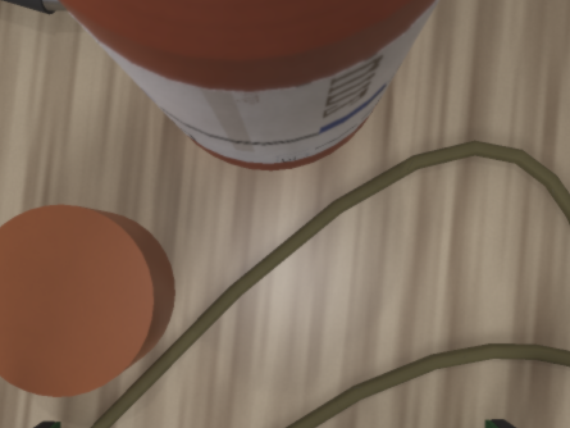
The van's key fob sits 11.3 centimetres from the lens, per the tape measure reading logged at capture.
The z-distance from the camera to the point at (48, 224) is 13.6 centimetres.
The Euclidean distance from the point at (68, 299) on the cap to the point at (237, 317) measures 4.5 centimetres.
